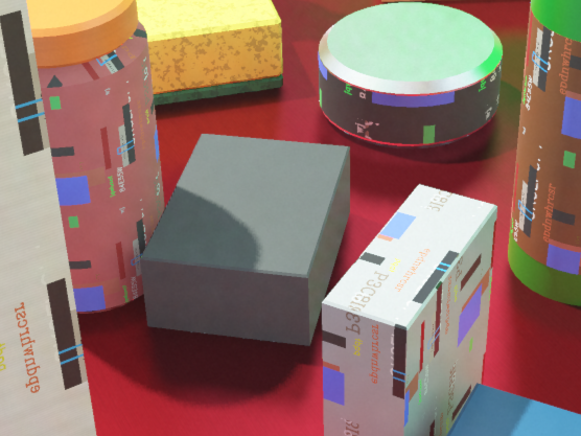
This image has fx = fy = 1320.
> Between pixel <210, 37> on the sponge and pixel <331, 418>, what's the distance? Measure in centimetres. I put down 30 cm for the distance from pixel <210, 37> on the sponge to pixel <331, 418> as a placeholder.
26.2 cm
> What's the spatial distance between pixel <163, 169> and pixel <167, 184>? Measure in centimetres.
1.2 cm
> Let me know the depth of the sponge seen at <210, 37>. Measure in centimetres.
62.5 cm
